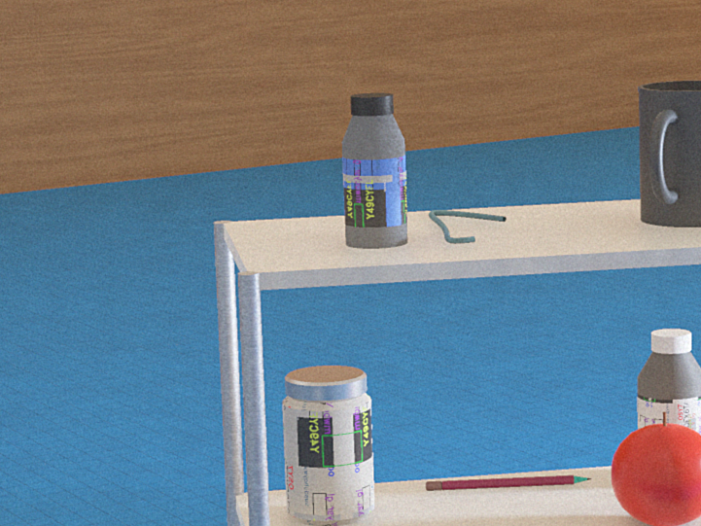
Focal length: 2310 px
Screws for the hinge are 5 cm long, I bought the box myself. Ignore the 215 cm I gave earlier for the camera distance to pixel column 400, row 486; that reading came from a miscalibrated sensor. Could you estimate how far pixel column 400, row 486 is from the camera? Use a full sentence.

Relative to the camera, pixel column 400, row 486 sits at a depth of 179 cm.

